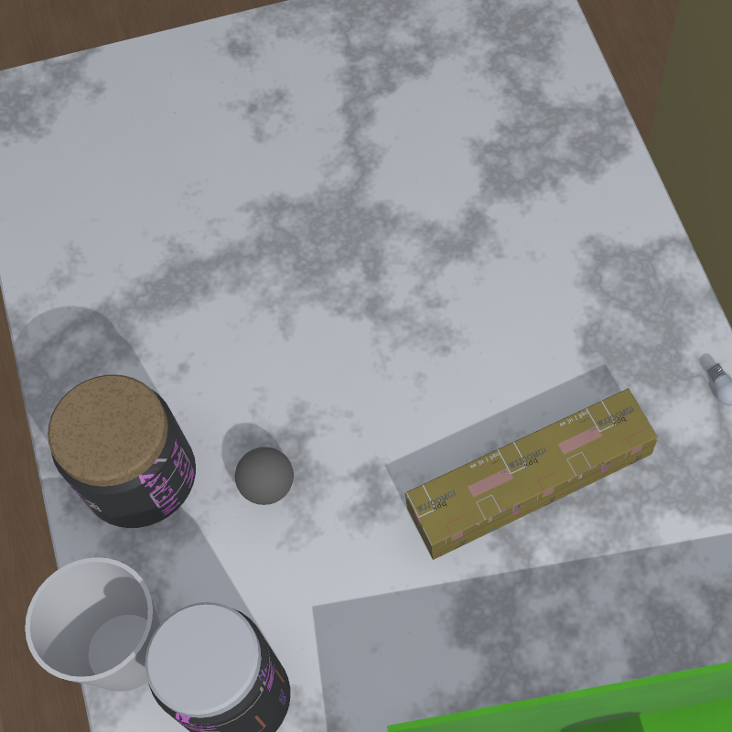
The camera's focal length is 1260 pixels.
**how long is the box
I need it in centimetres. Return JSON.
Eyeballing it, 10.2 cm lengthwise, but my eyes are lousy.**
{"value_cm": 19}

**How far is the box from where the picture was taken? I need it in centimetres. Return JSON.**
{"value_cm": 92.3}

